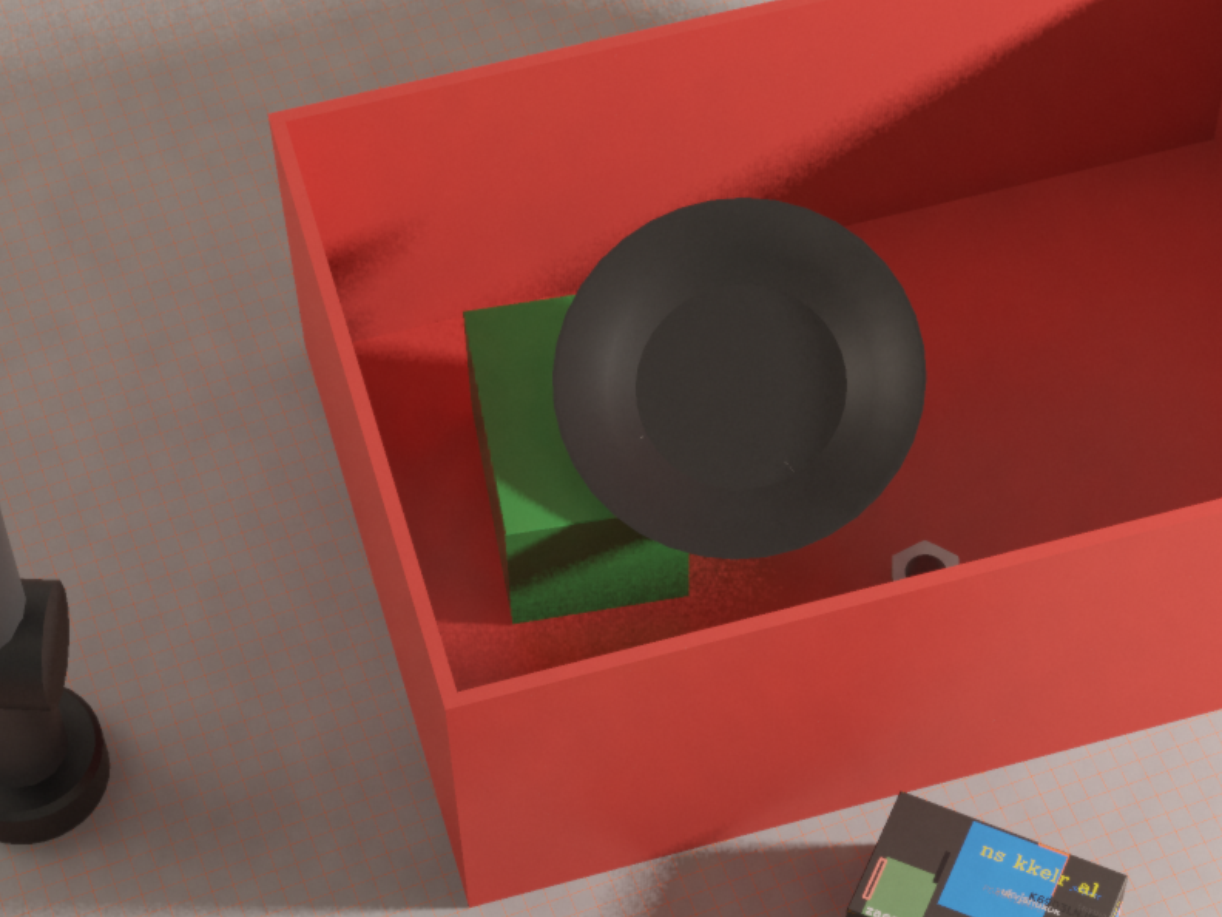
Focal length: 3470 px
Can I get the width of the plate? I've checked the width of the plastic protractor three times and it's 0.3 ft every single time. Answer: My estimate is 0.7 ft.
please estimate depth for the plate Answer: 6.4 ft from the camera.
